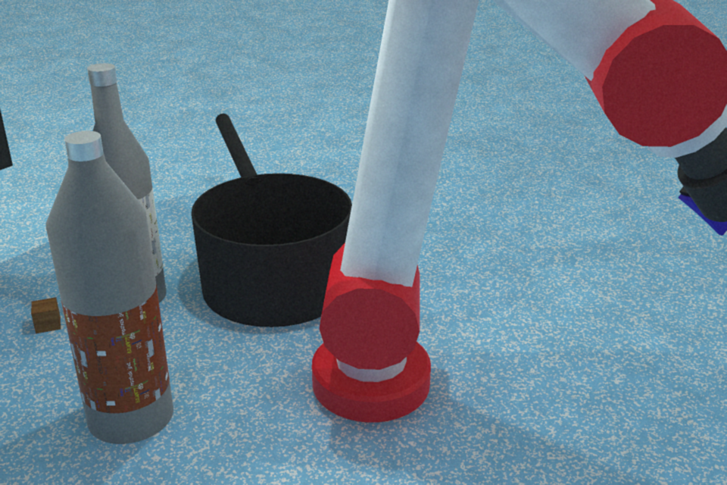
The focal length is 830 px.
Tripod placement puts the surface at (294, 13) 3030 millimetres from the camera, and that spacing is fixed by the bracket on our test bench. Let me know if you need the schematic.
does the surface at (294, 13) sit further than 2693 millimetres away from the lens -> Yes.
